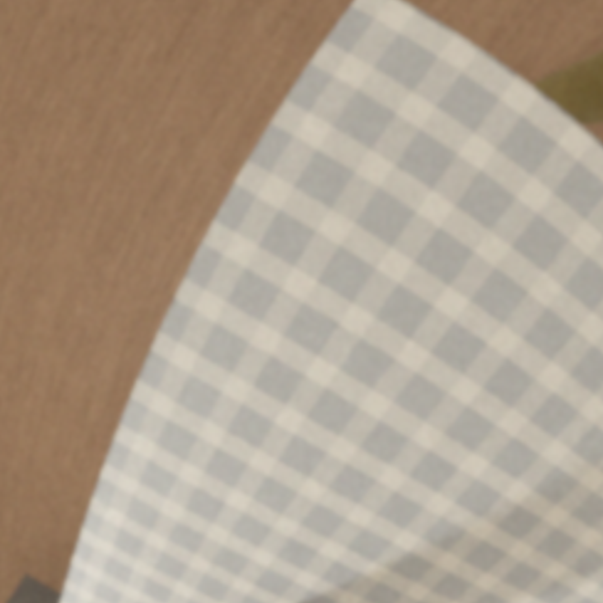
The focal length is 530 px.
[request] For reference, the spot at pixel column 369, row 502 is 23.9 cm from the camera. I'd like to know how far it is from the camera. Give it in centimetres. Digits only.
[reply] 23.9
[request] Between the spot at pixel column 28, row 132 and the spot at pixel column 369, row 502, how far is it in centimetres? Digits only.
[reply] 112.5
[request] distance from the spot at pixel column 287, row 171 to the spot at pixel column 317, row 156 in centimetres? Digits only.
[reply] 1.3
